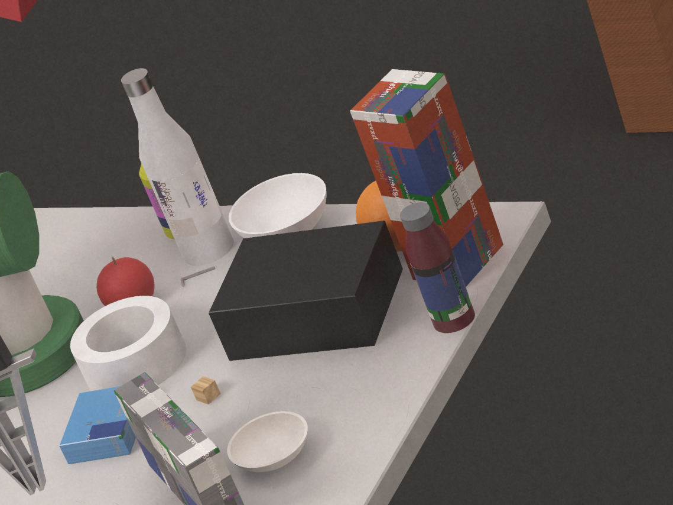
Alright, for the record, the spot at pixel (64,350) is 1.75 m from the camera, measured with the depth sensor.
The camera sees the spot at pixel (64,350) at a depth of 1.75 m.
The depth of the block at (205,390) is 1.65 m.
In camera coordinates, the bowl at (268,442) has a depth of 1.59 m.
